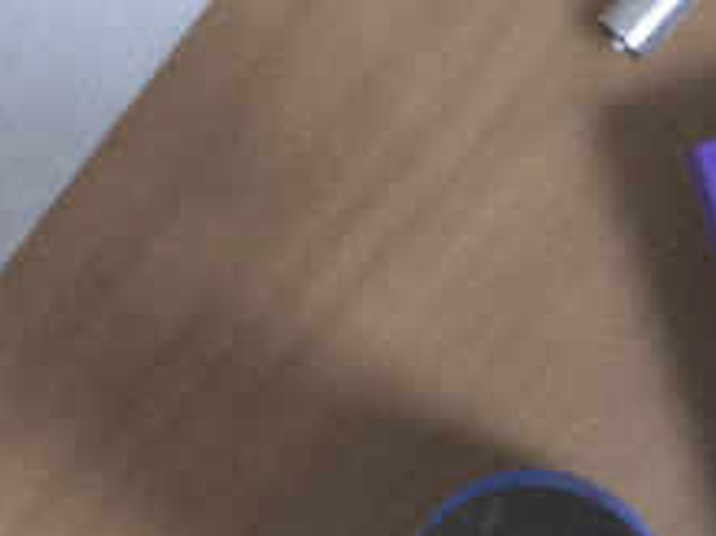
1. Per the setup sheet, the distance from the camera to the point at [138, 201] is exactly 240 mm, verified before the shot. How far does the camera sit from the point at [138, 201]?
240 mm
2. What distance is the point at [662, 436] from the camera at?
225 mm
